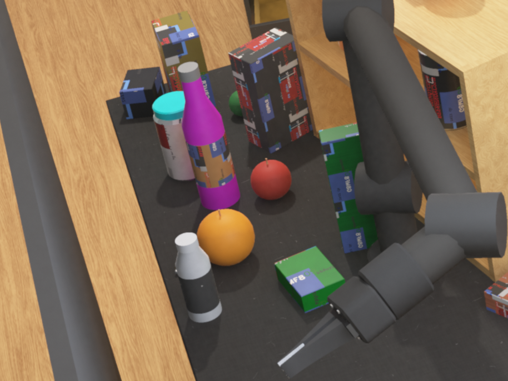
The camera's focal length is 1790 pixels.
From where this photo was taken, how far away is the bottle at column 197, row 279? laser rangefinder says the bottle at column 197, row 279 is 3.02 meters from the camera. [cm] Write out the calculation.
Depth = 302.0 cm (as stated)
There's nothing to calculate: the depth is 302.0 cm.
